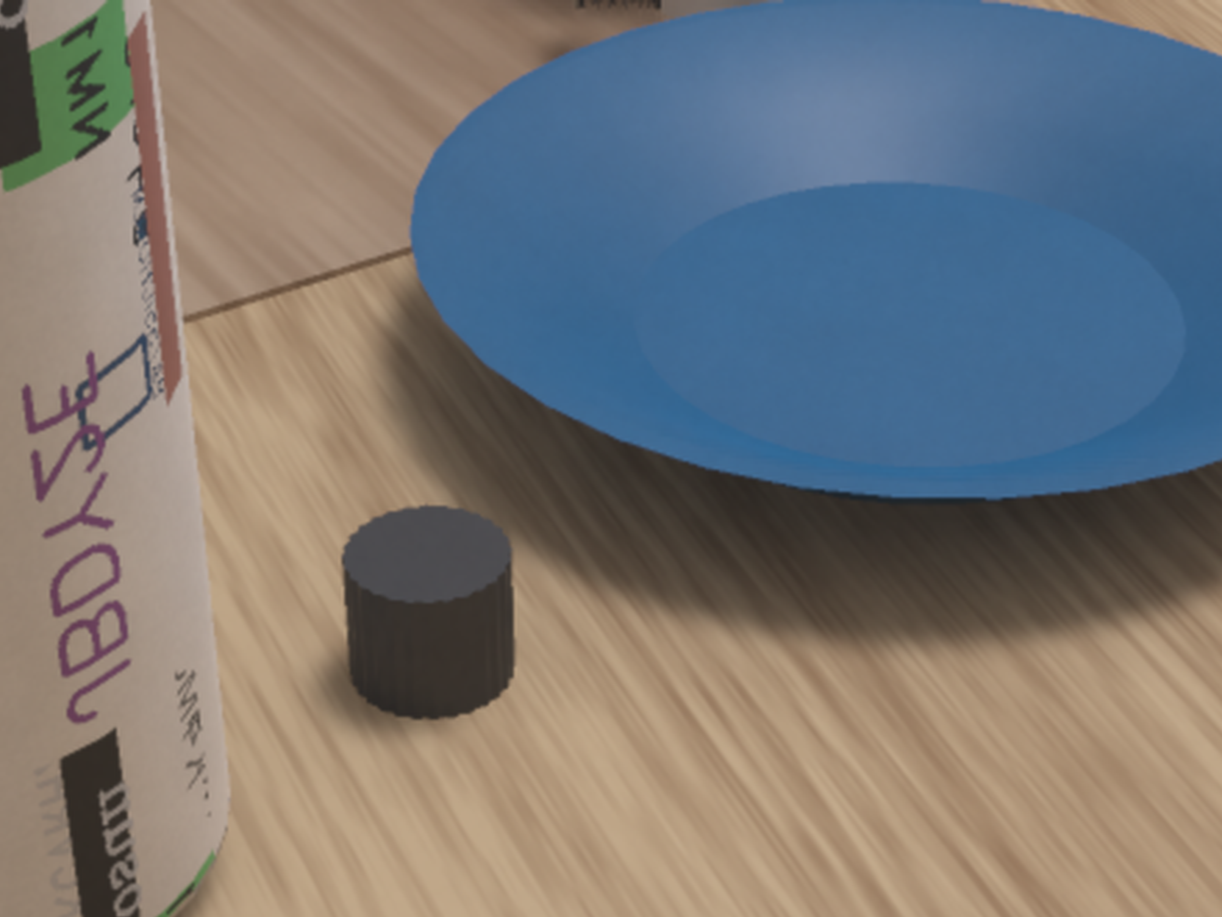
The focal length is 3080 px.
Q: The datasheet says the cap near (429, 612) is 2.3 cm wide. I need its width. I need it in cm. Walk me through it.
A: Real size = 2.3 cm (given)
There's nothing to calculate: the width is 2.3 cm.
